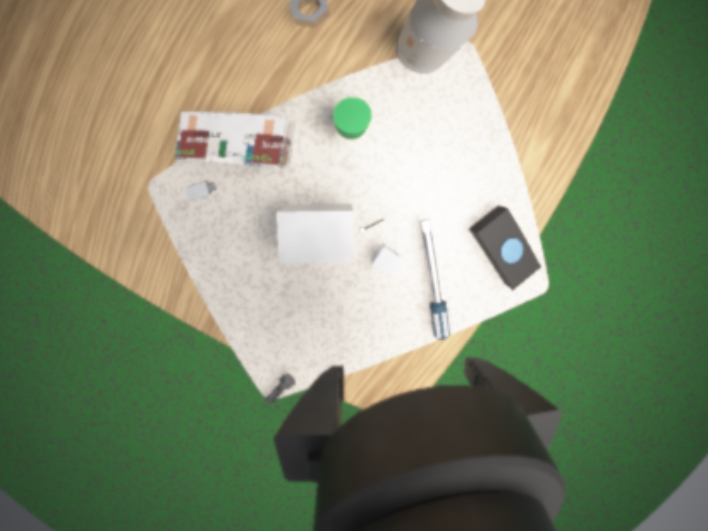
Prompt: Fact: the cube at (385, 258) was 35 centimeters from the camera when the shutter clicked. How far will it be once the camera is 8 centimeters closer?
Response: 27 centimeters

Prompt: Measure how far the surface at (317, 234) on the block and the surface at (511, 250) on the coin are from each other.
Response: 20.9 centimeters

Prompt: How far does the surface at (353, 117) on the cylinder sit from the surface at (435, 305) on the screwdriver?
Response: 21.8 centimeters

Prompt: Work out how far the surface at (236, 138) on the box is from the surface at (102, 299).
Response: 149.5 centimeters

